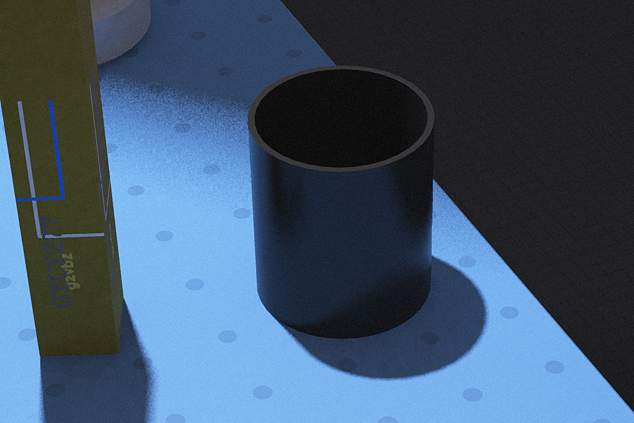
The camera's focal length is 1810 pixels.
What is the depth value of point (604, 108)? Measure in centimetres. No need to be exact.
around 238 cm

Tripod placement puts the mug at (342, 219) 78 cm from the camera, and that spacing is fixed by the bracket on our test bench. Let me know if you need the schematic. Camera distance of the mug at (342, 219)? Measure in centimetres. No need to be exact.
78 cm

